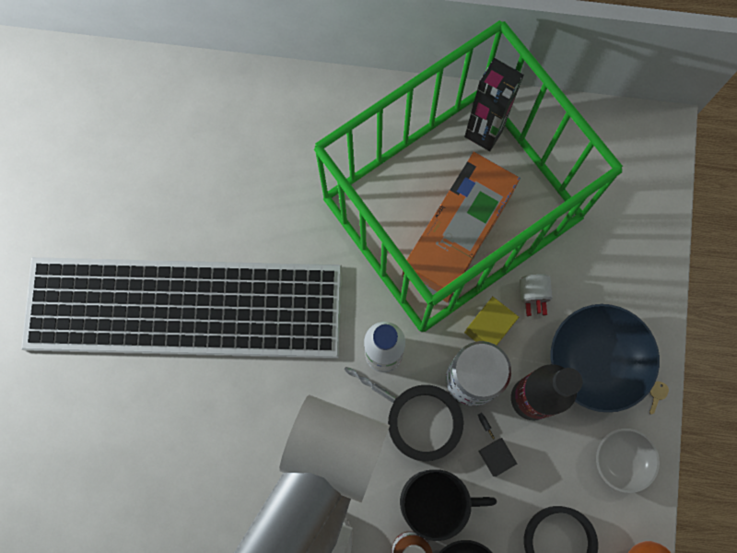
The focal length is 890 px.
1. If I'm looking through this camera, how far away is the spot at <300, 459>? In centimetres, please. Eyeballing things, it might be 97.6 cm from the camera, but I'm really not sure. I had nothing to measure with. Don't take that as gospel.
around 78.4 cm
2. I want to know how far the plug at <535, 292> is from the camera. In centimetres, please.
around 120.7 cm
